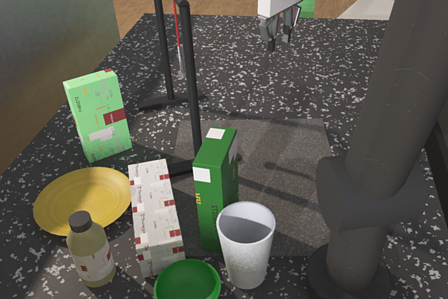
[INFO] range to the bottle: 60.1 centimeters
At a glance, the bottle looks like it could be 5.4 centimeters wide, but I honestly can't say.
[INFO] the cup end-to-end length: 12.5 centimeters
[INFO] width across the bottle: 5.2 centimeters
